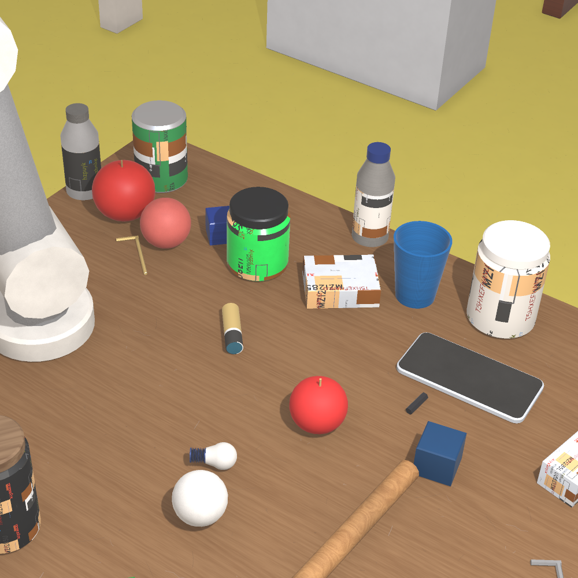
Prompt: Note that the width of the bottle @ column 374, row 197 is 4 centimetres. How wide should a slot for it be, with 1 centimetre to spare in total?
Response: 5 centimetres.

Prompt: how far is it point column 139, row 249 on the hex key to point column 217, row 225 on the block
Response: 9 centimetres.

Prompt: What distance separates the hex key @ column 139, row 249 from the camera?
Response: 127 centimetres.

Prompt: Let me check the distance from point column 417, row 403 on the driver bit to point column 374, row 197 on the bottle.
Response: 26 centimetres.

